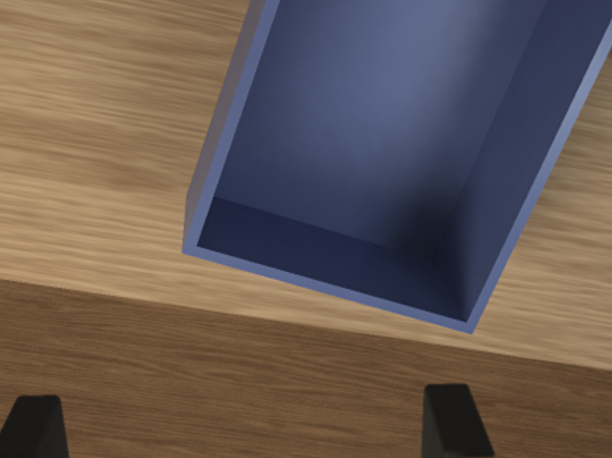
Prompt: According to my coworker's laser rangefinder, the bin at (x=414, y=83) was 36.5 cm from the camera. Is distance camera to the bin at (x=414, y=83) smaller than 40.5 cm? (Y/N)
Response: Y.

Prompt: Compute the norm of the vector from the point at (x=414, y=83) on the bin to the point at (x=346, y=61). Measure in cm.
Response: It comes to 3.2 cm.

